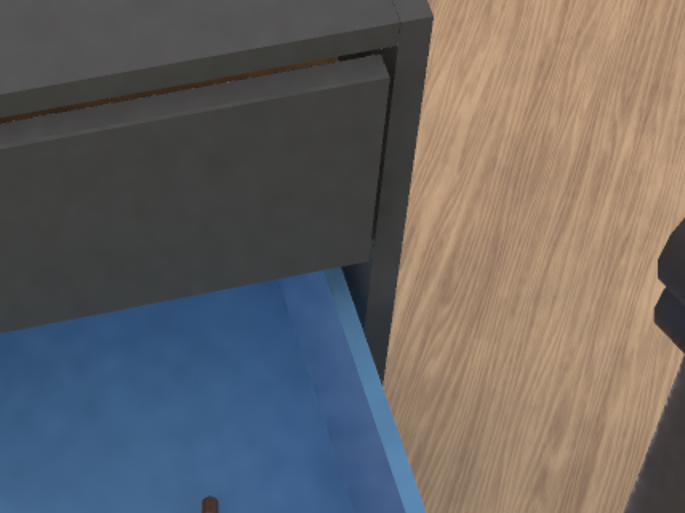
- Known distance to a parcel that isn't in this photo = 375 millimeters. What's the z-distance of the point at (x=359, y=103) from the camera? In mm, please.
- around 802 mm
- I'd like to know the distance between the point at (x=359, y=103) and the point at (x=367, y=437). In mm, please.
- around 171 mm
